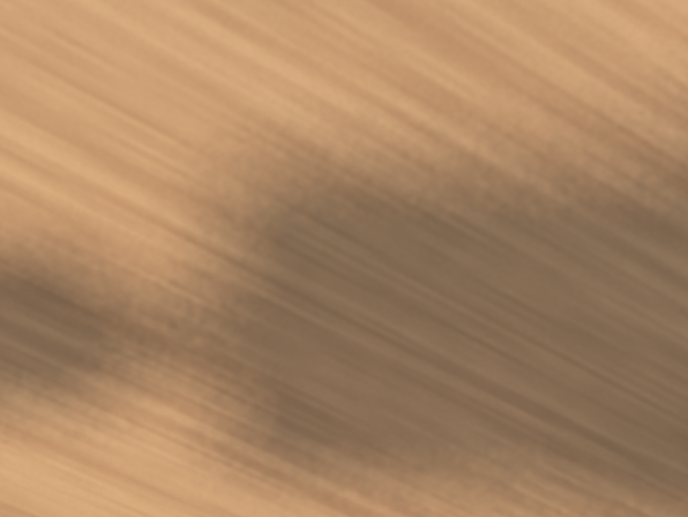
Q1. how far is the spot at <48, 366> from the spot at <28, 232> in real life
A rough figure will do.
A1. Around 2 cm, point to point.

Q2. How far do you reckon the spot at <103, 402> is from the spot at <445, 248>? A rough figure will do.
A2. Roughly 6 cm in a straight line.

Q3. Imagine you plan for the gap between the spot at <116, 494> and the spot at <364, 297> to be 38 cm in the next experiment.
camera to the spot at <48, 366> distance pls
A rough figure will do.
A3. Roughly 16 cm.

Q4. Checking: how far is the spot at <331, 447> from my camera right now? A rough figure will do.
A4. Looks like 17 cm.

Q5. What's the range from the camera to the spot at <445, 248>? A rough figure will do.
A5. The spot at <445, 248> sits about 15 cm away.

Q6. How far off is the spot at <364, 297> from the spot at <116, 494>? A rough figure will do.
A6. Close to 5 cm.

